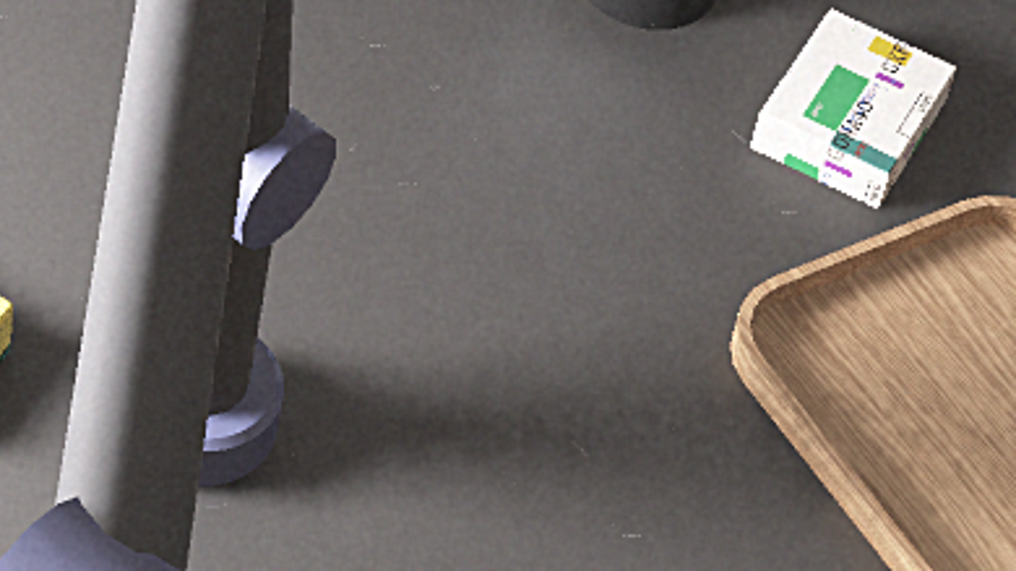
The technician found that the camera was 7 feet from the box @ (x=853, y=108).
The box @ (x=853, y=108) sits 7 feet from the camera.
